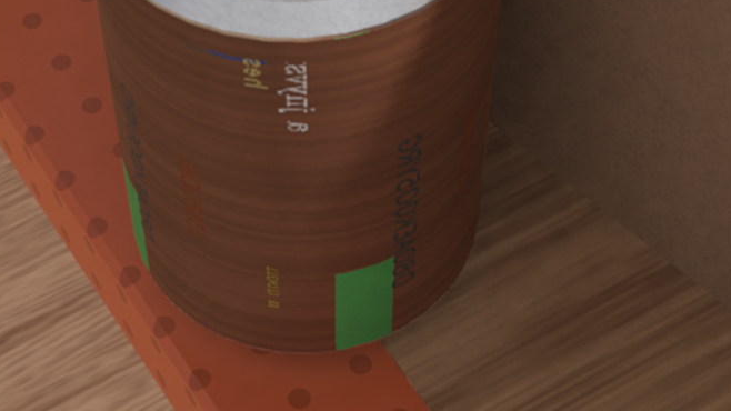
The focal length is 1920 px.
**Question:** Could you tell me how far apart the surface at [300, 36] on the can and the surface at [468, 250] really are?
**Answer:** 106 mm.

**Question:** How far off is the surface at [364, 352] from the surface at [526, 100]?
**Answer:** 65 mm.

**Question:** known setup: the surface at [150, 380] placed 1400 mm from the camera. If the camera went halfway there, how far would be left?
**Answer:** 700 mm.

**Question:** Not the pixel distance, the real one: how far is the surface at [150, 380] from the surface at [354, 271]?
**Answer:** 1041 mm.

